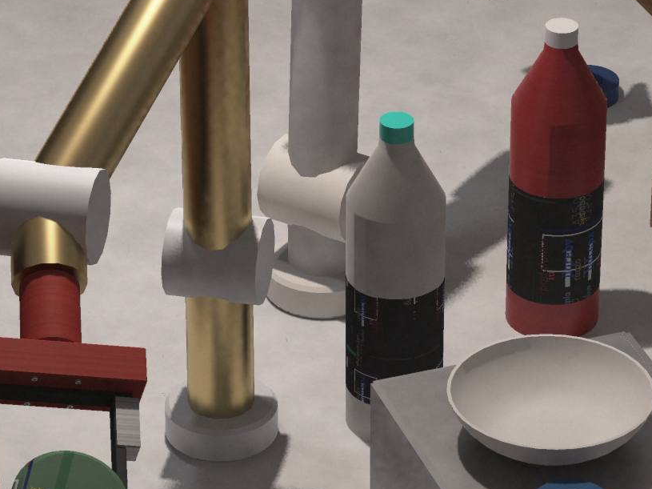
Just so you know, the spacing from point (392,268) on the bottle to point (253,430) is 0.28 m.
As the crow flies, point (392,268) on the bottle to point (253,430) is 0.28 m.
